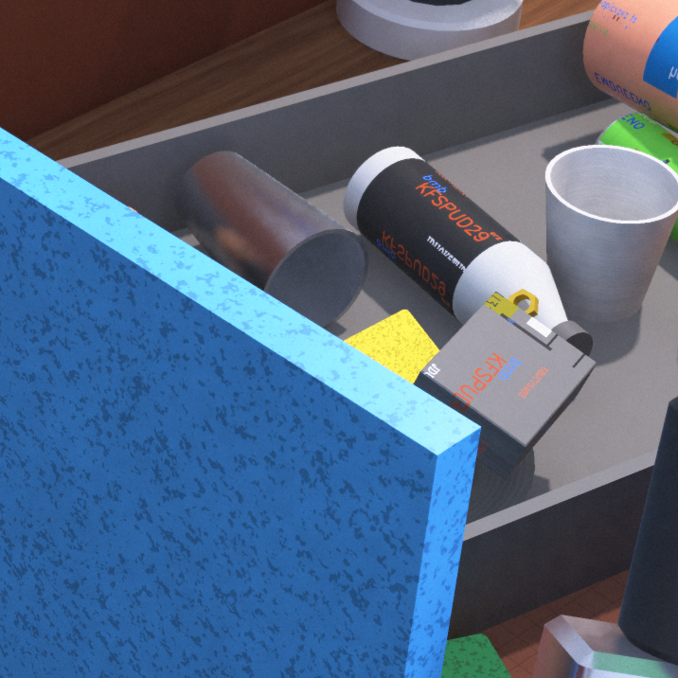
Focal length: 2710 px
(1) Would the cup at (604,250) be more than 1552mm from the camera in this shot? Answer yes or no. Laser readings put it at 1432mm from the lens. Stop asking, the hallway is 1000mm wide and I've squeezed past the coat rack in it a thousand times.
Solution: No.
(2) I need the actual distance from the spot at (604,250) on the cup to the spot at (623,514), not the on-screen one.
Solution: 198mm.
